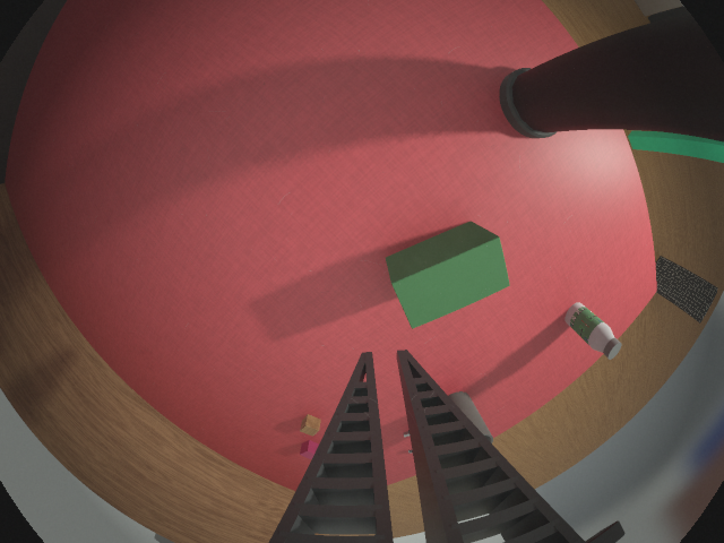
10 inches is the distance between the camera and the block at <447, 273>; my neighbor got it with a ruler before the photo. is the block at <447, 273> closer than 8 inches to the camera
nope

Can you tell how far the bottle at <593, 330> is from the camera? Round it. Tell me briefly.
12 inches from the camera.

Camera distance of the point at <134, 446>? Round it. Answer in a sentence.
The camera is 15 inches from the point at <134, 446>.

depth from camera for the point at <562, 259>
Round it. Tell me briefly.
13 inches from the camera.

